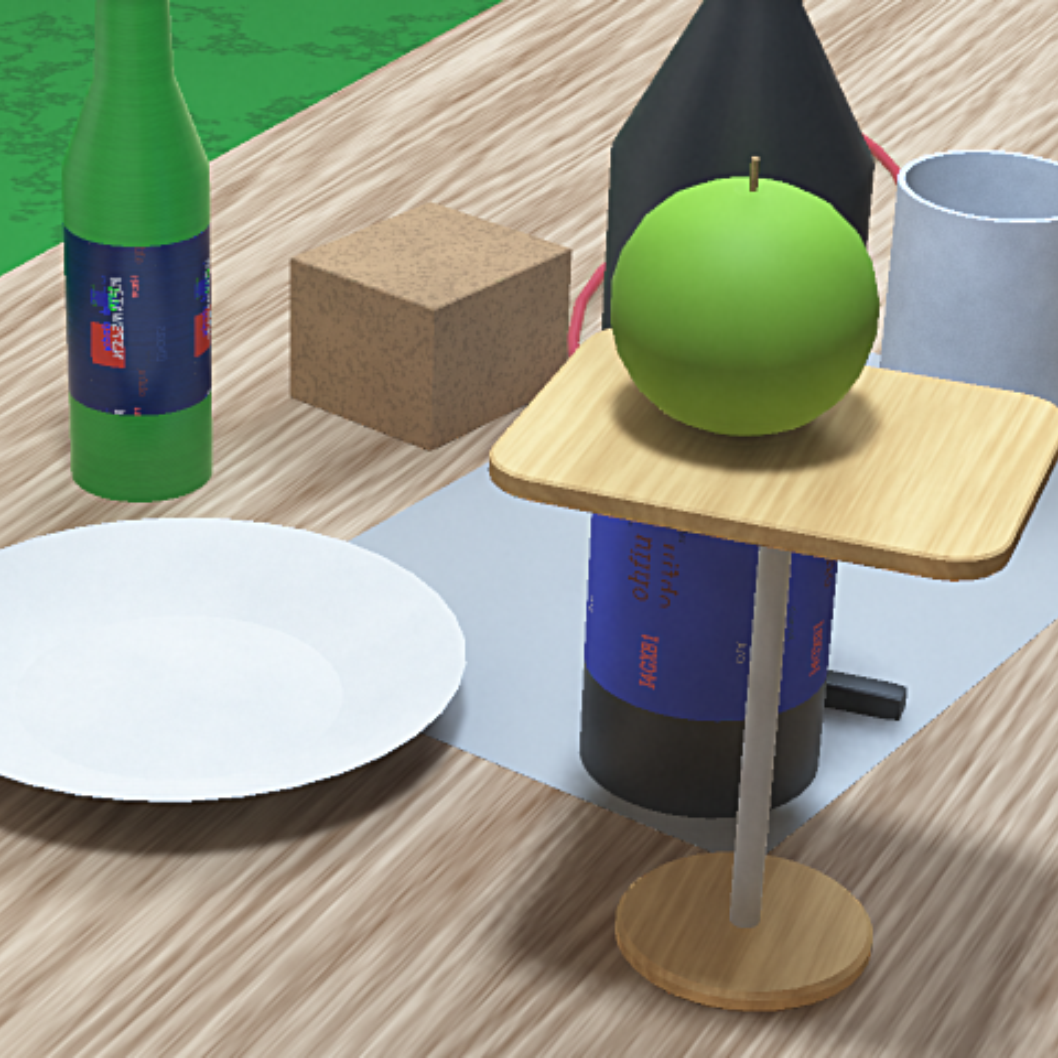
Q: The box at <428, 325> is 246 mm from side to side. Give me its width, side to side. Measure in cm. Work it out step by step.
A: True size = 24.6 cm (from the question)
No estimate is needed, so the answer is 24.6 cm.
